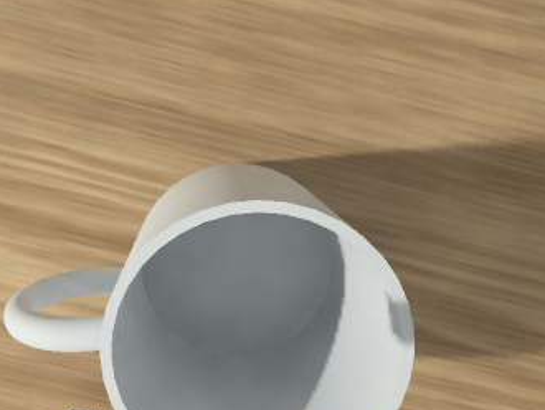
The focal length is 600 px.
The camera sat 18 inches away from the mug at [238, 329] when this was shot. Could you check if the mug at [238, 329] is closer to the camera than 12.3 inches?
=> no
